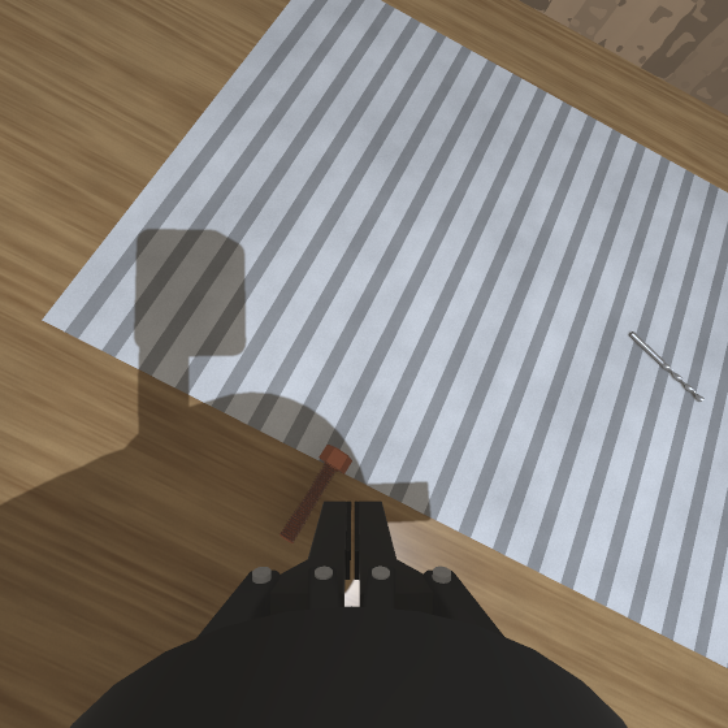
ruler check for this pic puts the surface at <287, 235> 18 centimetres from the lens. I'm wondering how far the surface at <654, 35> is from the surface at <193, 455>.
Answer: 53.9 centimetres.
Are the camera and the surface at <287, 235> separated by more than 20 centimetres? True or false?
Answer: False.
